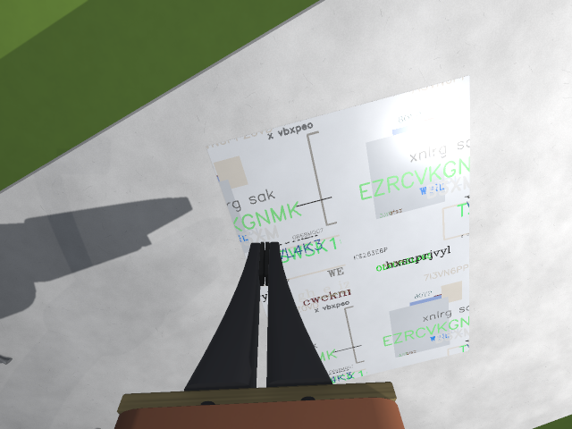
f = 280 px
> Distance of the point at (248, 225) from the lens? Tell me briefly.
Somewhere near 25 centimetres.
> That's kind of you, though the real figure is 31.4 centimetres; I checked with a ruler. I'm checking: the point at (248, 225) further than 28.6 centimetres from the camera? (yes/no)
yes
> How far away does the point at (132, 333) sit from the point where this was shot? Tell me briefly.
35.9 centimetres.
